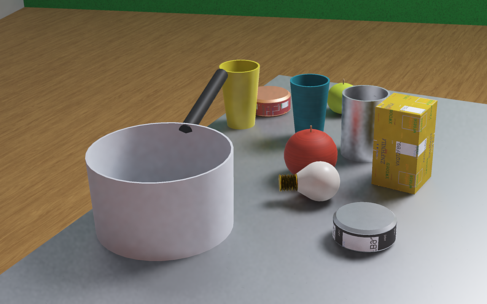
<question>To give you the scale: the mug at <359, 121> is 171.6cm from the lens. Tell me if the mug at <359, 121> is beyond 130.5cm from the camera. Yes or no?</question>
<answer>Yes.</answer>
